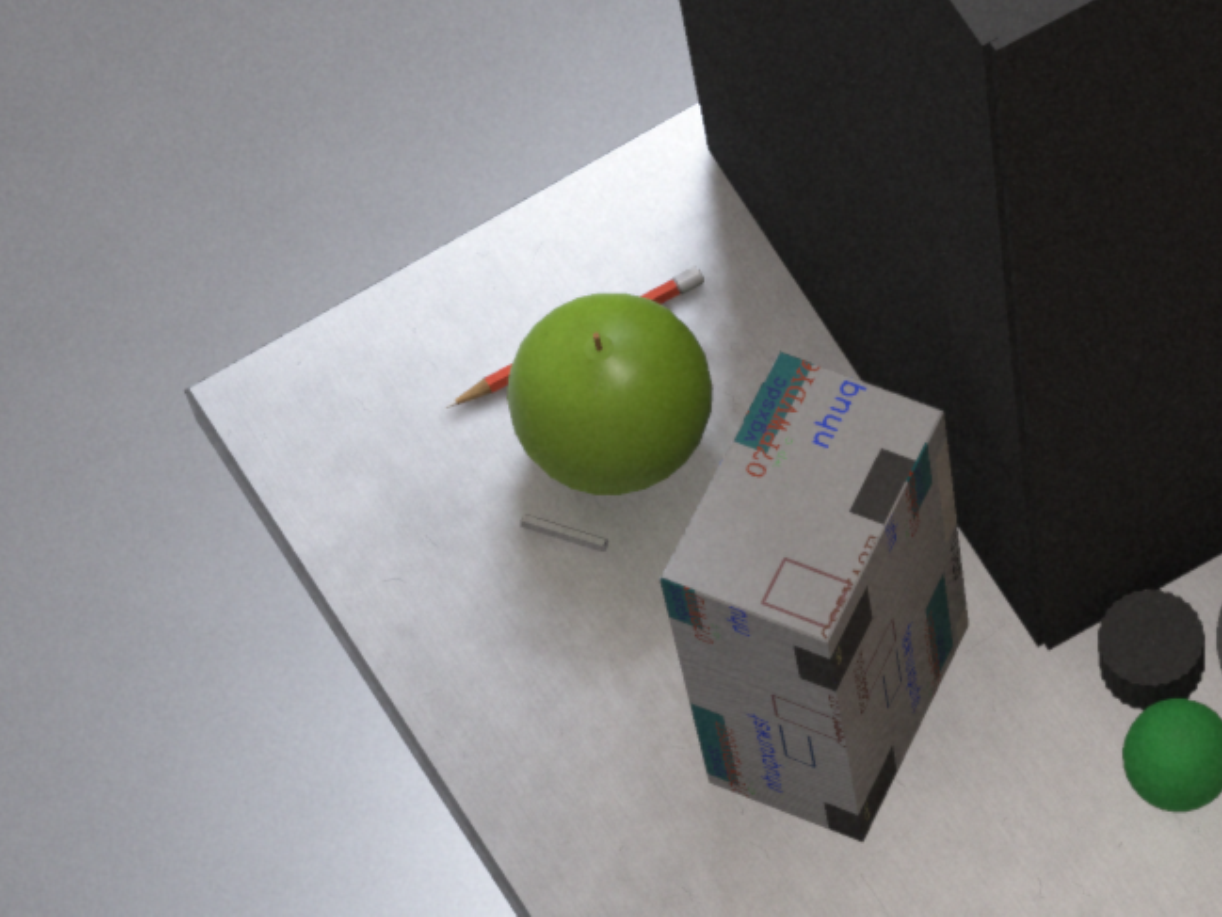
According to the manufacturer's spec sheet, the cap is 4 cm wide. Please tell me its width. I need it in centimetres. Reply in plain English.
4 cm
